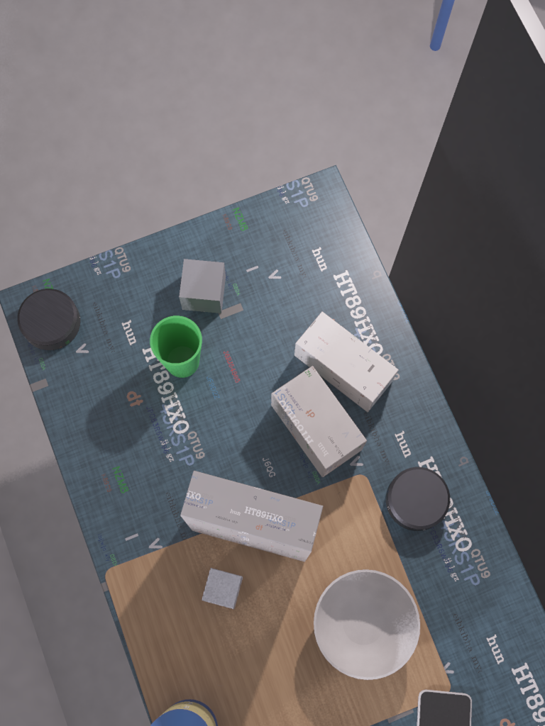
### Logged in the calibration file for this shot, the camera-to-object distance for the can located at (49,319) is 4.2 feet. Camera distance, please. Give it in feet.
4.2 feet

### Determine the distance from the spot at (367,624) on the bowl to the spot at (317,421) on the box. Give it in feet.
0.9 feet

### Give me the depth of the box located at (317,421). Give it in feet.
4 feet

